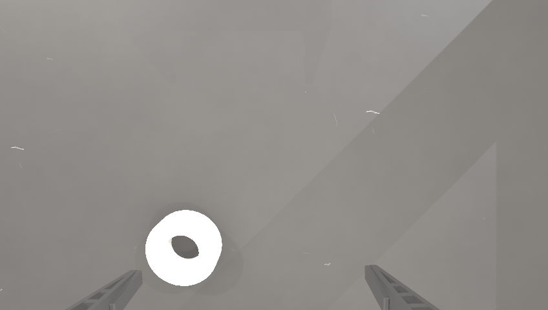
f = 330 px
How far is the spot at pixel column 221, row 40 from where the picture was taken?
29 centimeters

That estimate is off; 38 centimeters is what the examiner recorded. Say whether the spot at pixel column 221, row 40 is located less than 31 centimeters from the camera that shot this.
no

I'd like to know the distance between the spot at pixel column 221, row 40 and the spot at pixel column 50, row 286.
39 centimeters

